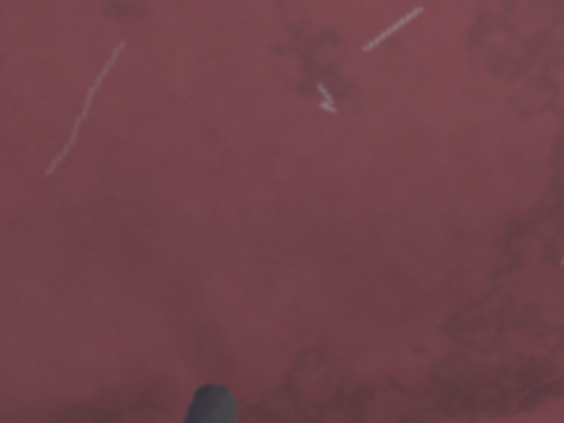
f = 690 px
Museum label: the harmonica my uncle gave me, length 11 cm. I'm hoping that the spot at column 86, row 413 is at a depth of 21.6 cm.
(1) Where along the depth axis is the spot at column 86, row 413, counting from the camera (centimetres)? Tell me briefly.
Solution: Maybe 16.2 cm.
